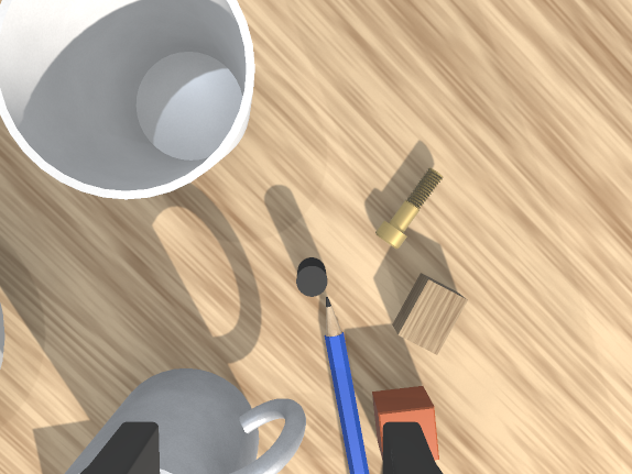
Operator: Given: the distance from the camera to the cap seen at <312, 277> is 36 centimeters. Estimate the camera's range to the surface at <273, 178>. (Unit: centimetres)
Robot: The depth is 39.1 centimeters.
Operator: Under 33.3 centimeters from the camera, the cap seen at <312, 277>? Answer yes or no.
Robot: no
